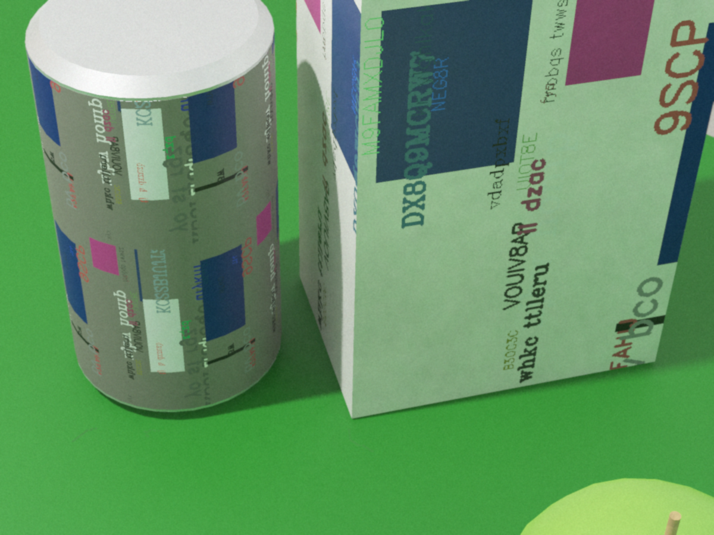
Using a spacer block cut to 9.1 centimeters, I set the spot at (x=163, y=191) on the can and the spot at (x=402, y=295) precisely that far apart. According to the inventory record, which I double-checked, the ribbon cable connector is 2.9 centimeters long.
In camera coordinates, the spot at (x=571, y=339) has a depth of 50.3 centimeters.
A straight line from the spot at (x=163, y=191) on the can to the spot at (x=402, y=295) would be 9.1 centimeters long.
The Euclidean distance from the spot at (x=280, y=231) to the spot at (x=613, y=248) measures 16.1 centimeters.
